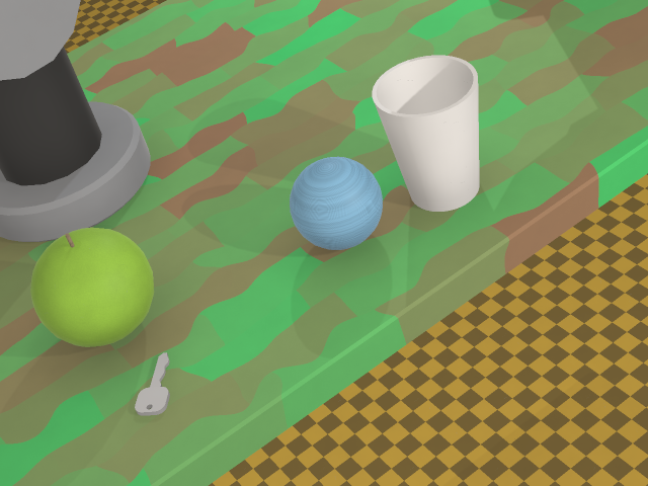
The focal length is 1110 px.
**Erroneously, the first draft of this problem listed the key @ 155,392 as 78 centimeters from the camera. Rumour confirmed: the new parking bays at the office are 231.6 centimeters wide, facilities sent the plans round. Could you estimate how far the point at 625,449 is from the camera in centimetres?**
roughly 166.9 centimeters

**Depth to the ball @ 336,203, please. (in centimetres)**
roughly 72.3 centimeters

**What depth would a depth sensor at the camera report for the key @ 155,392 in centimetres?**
roughly 70 centimeters

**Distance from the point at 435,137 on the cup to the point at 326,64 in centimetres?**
roughly 25.6 centimeters

